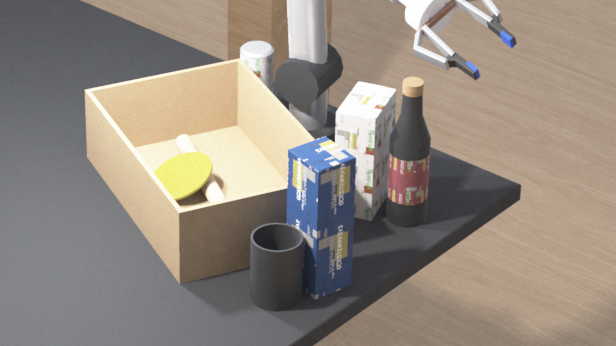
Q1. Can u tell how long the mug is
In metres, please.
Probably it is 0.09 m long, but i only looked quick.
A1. Roughly 0.12 meters.

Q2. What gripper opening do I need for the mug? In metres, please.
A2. Roughly 0.07 meters.

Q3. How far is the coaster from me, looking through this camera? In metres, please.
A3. Roughly 3.26 meters.

